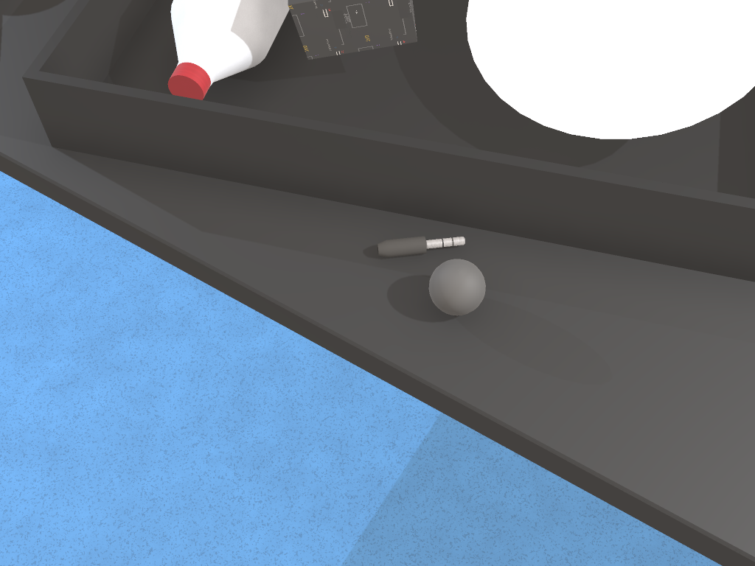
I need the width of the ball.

roughly 3.9 cm

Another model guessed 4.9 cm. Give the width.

roughly 3.9 cm

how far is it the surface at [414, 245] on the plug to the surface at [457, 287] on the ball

roughly 6.6 cm

